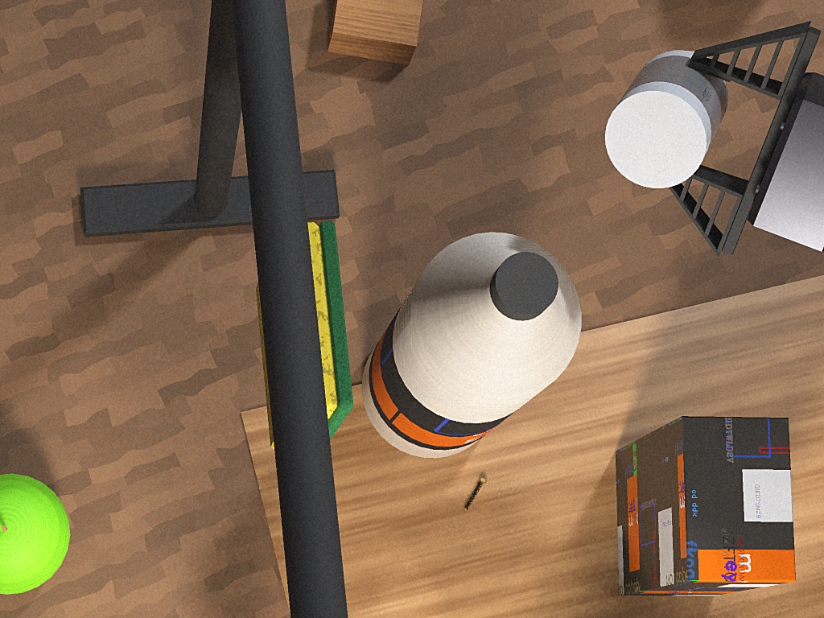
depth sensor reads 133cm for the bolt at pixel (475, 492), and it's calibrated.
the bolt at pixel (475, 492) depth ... 133cm.
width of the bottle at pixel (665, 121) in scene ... 5cm.
